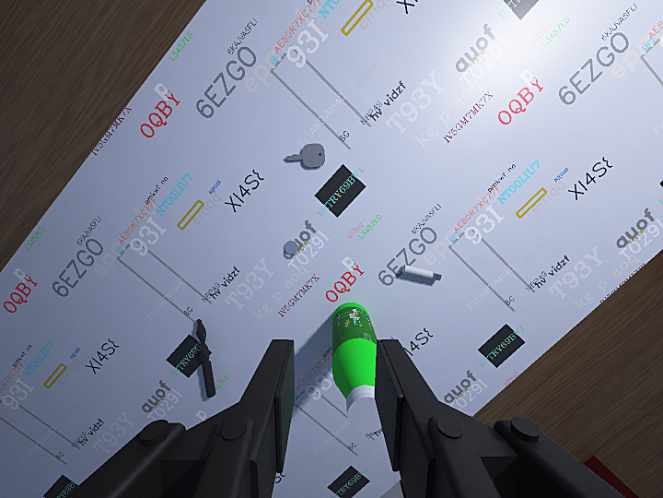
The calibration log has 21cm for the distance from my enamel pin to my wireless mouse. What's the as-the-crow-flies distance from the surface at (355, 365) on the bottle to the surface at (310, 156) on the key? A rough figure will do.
approx 24cm
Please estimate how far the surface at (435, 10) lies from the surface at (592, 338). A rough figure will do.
~162cm
